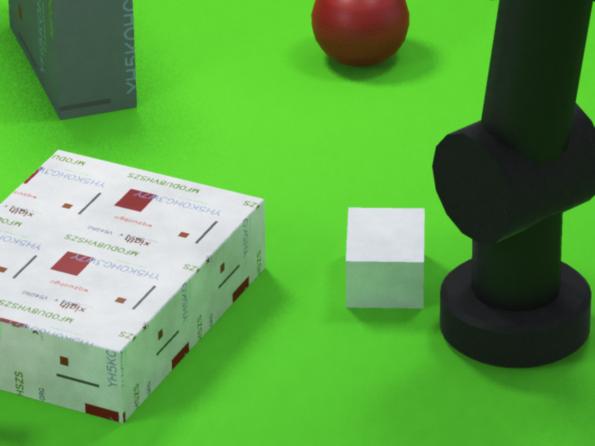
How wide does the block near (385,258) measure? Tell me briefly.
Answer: The span of the block near (385,258) from edge to edge is 0.06 meters.
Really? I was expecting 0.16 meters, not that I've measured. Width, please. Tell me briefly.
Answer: For the block near (385,258), the width is 0.06 meters.
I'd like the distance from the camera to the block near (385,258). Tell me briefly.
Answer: The block near (385,258) sits 2.41 meters from the camera.
